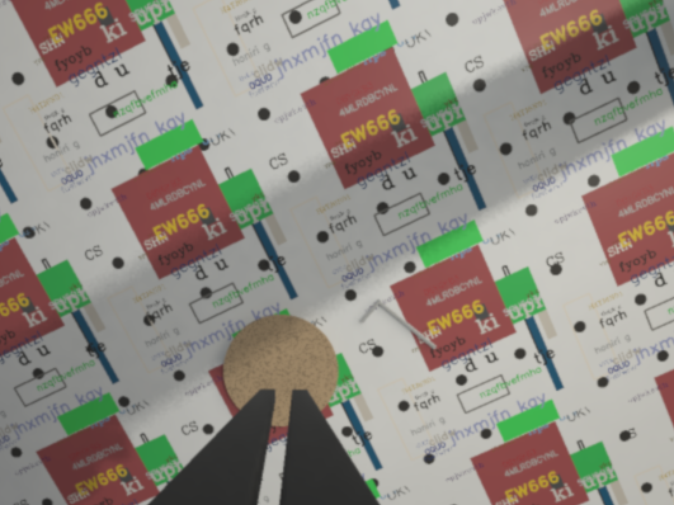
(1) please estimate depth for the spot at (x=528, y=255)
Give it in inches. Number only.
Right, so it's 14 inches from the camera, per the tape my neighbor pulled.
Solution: 14
